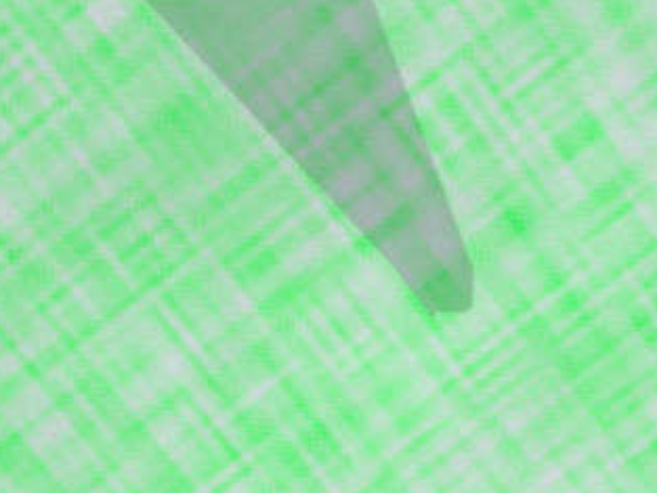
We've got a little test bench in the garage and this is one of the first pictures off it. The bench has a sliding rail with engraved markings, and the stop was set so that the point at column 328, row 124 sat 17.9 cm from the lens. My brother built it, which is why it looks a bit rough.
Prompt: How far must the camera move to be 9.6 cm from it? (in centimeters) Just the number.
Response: 8.3

